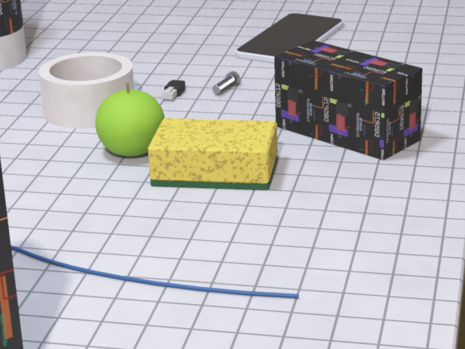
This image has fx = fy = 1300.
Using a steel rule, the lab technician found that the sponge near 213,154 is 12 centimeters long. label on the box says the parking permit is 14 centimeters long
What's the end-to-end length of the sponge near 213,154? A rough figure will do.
From what you told me, 12 centimeters.
